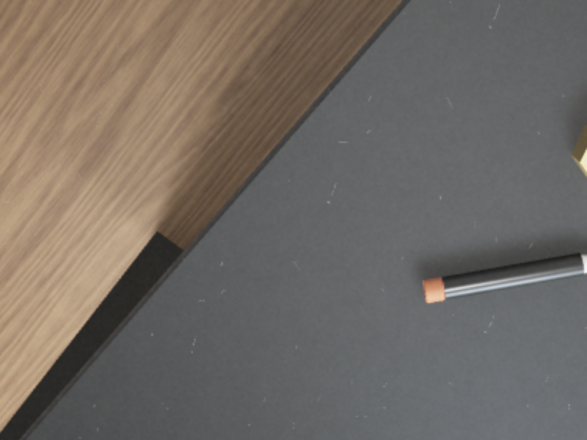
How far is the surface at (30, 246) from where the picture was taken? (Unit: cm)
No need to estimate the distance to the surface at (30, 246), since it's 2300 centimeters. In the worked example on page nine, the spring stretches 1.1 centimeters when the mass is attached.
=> About 130.8 centimeters, going by the photo. Is 2300 centimeters a typo?
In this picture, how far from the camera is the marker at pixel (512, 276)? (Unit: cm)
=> 44.3 centimeters.
